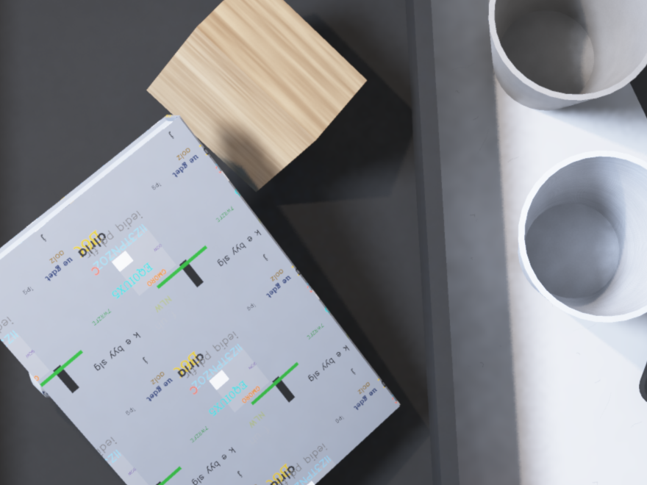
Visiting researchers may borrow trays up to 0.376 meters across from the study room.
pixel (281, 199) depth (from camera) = 0.762 meters
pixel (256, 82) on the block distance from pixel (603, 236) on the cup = 0.233 meters
